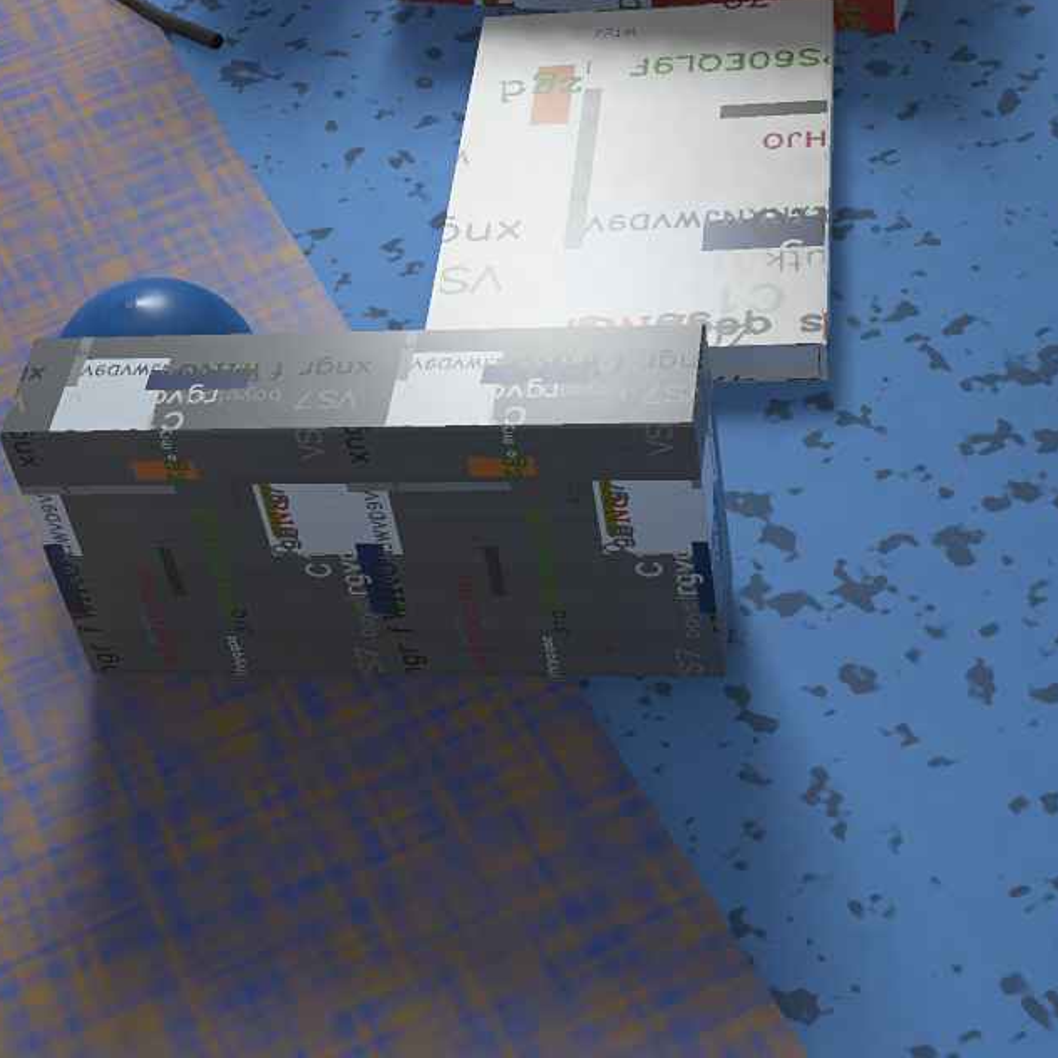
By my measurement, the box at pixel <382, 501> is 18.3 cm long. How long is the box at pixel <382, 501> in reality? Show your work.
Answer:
Real size = 18.3 cm (from the question)
Answer: 18.3 cm
